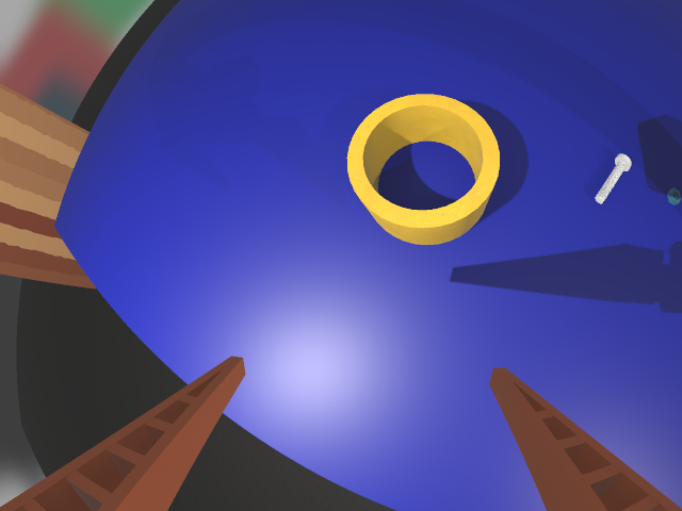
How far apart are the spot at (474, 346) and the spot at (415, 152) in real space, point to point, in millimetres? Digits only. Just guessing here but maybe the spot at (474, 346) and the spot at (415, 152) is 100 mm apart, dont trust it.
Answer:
155
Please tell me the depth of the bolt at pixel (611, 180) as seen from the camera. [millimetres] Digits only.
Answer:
160
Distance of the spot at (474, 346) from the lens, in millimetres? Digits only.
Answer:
188
